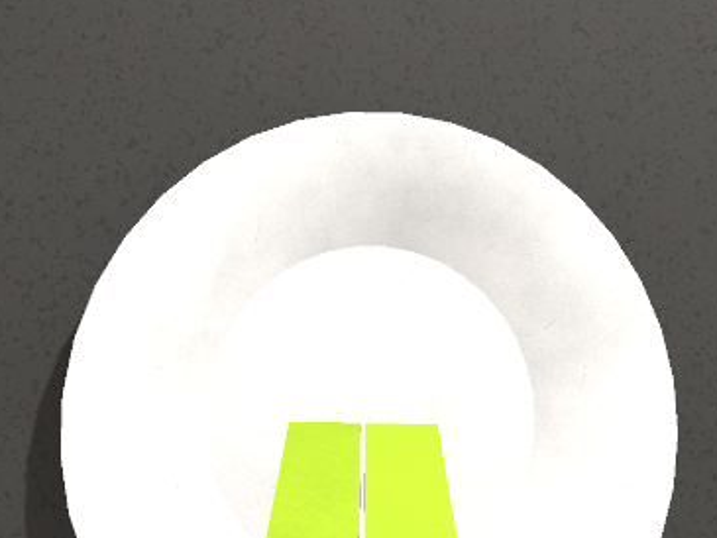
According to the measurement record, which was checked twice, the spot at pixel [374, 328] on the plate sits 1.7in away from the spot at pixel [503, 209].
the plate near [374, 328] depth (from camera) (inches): 9.7
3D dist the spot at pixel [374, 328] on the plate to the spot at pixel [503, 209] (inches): 1.7
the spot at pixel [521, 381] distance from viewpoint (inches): 9.9
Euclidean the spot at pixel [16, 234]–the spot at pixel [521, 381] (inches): 5
